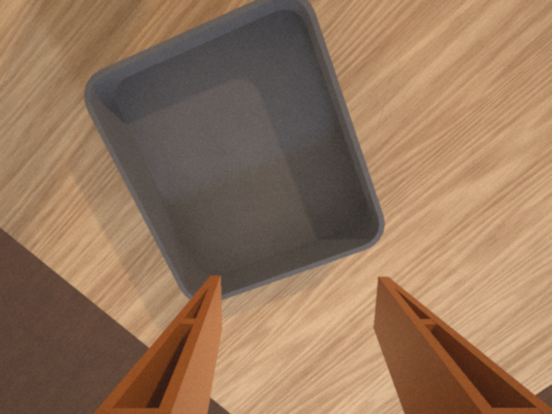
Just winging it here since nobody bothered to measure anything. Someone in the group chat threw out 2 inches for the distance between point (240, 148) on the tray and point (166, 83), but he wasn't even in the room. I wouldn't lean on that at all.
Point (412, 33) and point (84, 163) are 8.3 inches apart.
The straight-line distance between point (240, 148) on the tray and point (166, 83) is 2.2 inches.
